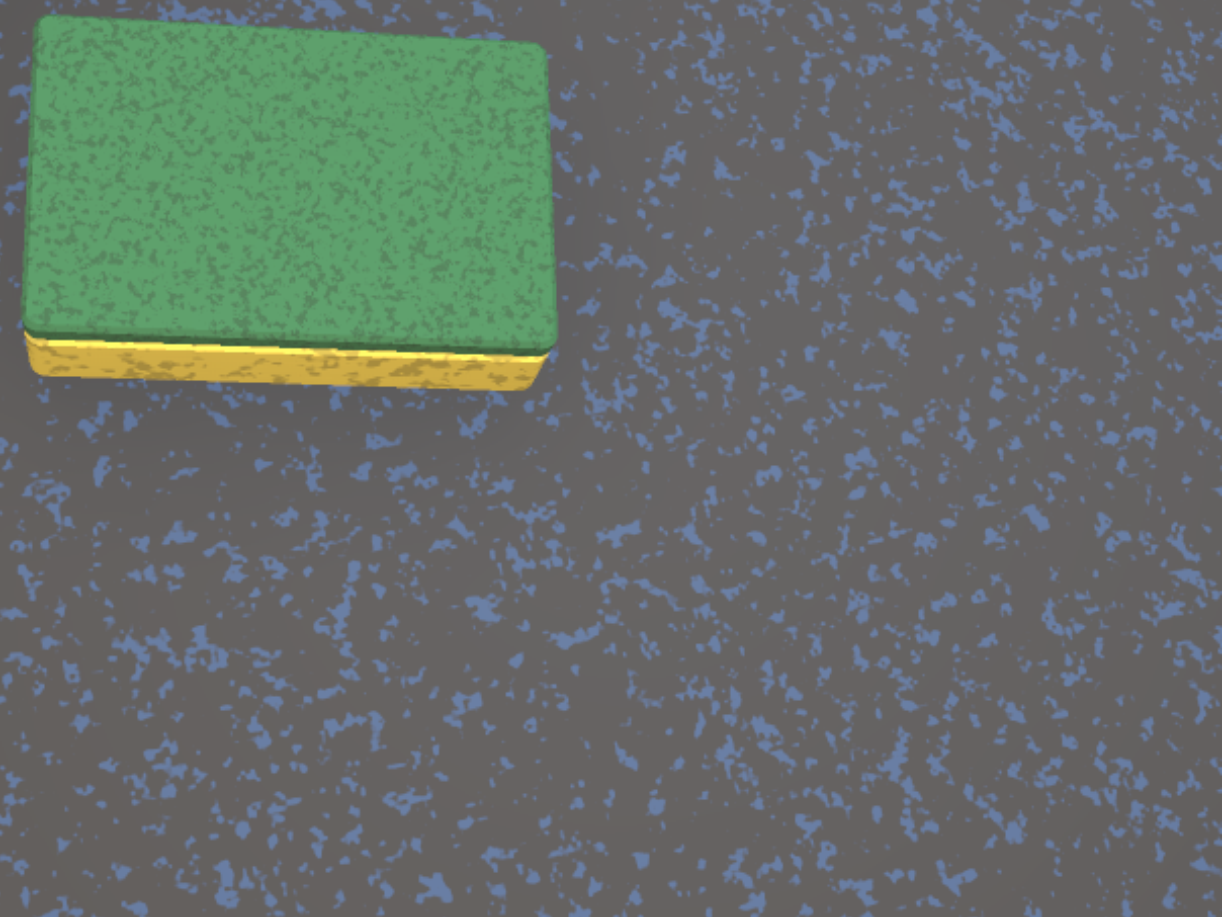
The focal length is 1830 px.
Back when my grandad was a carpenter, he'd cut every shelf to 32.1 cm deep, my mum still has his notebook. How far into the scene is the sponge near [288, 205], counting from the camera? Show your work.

Real size ≈ 9.7 cm
Edge pixels: (27, 194), (551, 214)
Size in pixels = √((551 - 27)² + (214 - 194)²) = 524 px
Distance = focal length × real size / size in pixels = 1830 × 9.7 / 524 = 33.9 cm
